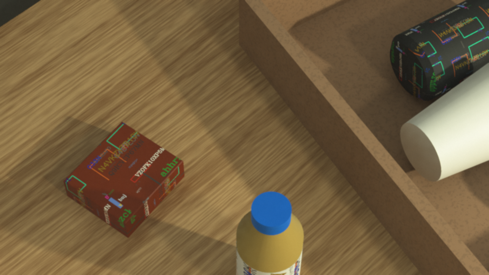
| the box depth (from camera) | 89 centimetres |
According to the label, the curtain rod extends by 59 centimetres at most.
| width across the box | 8 centimetres |
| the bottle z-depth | 77 centimetres |
